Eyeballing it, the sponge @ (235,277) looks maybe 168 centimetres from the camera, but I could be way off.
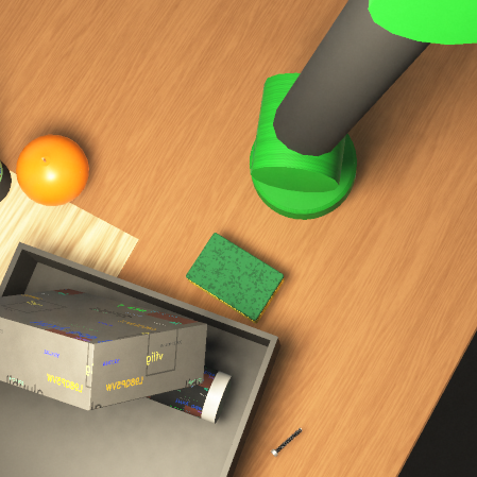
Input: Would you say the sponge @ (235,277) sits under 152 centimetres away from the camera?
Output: Yes
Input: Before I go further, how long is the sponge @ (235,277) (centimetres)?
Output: 10 centimetres
